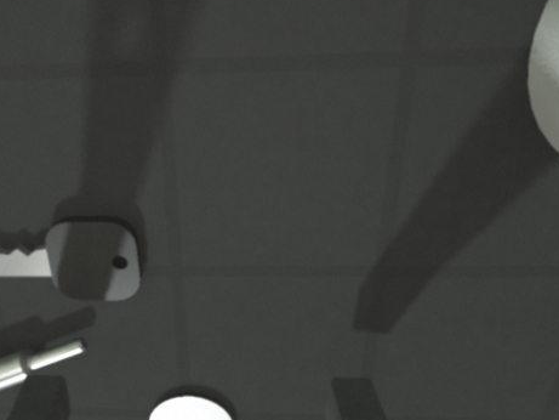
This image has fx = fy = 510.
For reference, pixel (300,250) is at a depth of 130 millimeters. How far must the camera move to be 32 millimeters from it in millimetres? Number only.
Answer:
98
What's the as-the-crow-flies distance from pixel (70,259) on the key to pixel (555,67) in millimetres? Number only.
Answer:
111
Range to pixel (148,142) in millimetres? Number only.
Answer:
114
